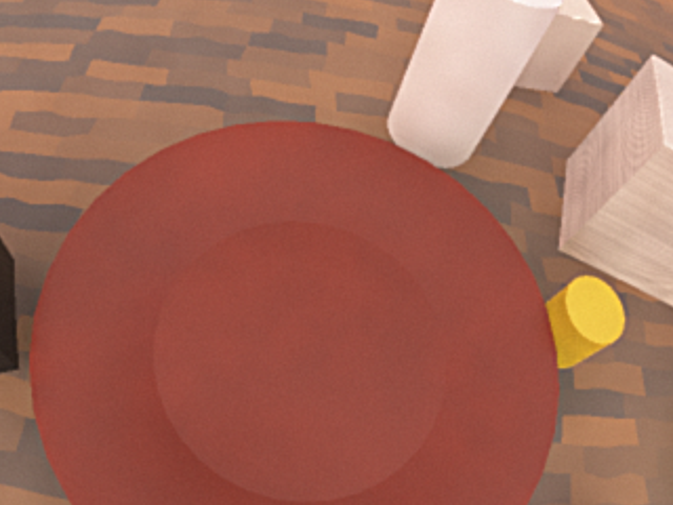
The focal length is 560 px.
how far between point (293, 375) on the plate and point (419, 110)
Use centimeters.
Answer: About 11.3 centimetres
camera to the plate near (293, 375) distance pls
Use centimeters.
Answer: About 17.5 centimetres
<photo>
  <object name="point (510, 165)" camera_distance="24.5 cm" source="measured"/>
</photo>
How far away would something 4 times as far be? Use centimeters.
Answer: 98 centimetres
